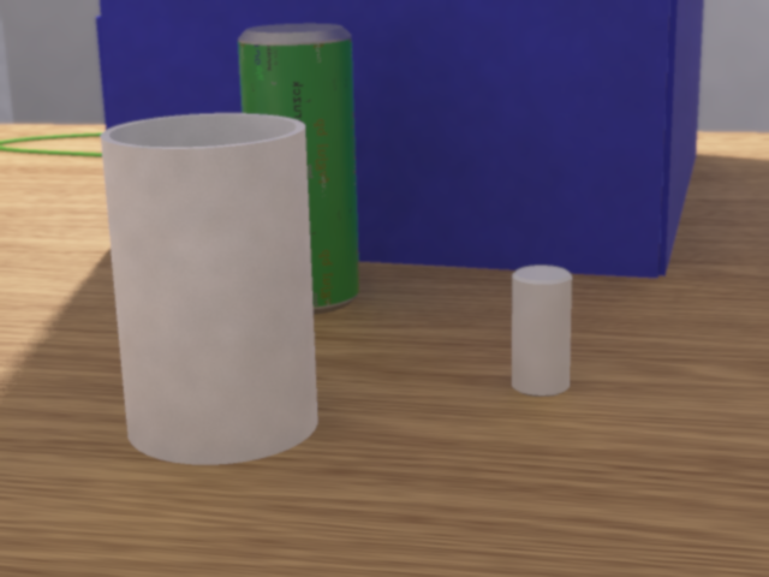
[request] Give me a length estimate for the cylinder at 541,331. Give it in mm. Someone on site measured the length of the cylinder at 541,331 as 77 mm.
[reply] 77 mm
